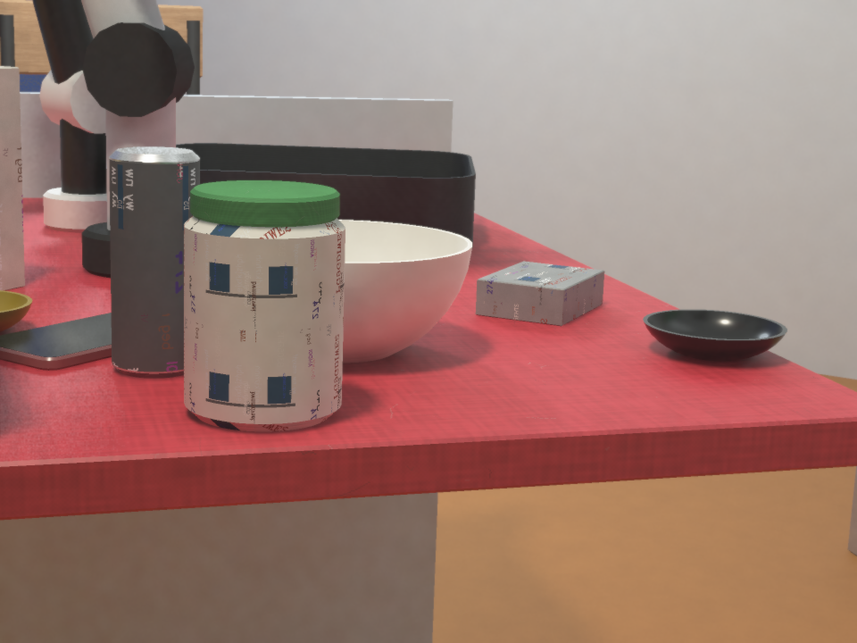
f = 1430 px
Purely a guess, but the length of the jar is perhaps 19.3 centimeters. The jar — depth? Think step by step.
Real size: about 13.7 cm
Edges: (264, 180), (264, 430)
Size in the image = 430 - 180 = 250 px
Depth = focal length * real size / size in the image = 1430 * 13.7 / 250 = 78.4 cm
